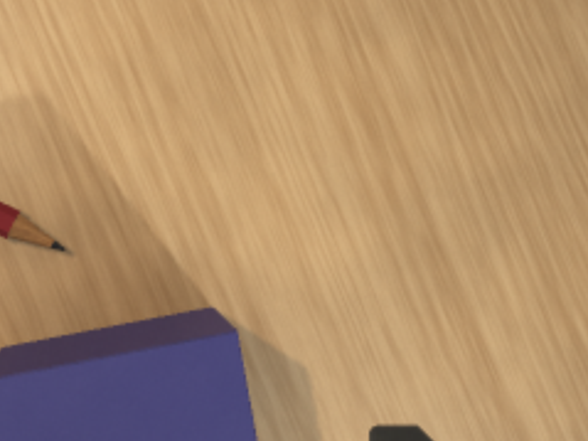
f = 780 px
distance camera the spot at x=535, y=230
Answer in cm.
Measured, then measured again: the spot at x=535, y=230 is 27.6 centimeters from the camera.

In camera coordinates, the spot at x=535, y=230 has a depth of 27.6 centimeters.

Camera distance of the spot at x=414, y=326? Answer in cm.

In camera coordinates, the spot at x=414, y=326 has a depth of 26.7 centimeters.

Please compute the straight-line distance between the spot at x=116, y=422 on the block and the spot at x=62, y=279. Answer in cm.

The Euclidean distance from the spot at x=116, y=422 on the block to the spot at x=62, y=279 measures 6.1 centimeters.

